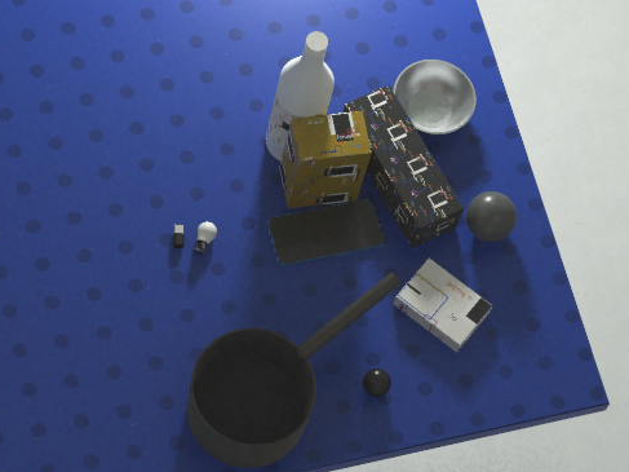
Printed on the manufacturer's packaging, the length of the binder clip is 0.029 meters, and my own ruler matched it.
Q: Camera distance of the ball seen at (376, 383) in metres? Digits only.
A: 3.51
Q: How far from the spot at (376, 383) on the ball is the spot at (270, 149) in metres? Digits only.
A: 0.39
